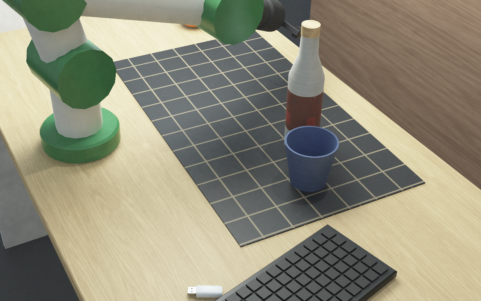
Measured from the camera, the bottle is 1130 mm away.
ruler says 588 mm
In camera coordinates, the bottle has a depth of 588 mm.
